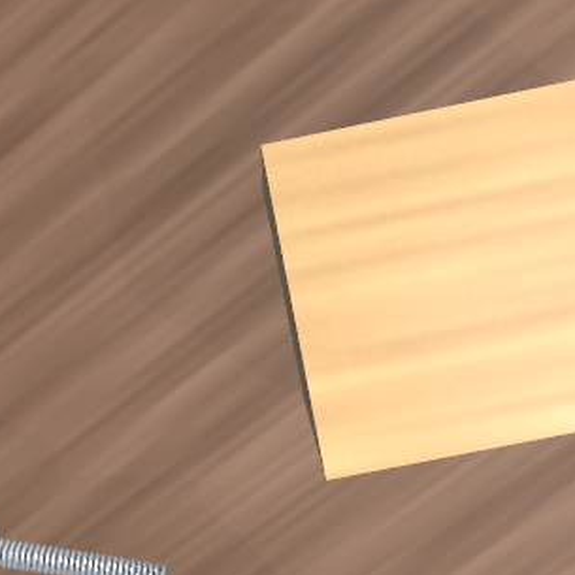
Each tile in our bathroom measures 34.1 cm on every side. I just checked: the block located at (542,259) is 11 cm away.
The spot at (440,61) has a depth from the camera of 17.3 cm.
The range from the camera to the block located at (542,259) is 11 cm.
